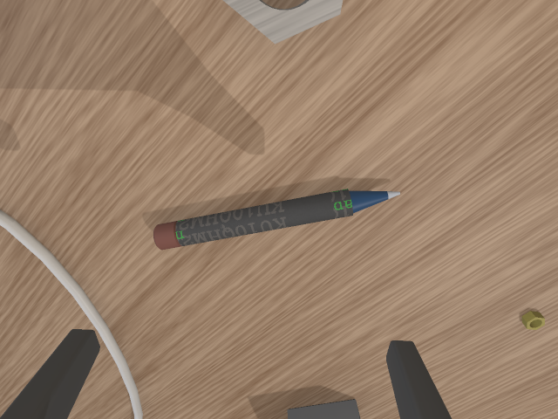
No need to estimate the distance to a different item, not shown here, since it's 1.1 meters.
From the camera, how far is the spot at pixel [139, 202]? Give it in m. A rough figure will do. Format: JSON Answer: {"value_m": 0.17}
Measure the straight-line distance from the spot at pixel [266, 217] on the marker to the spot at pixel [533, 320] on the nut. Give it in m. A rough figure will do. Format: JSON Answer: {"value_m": 0.17}
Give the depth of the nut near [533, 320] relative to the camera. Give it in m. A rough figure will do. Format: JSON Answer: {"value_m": 0.2}
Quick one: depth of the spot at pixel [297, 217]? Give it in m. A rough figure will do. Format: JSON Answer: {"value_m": 0.16}
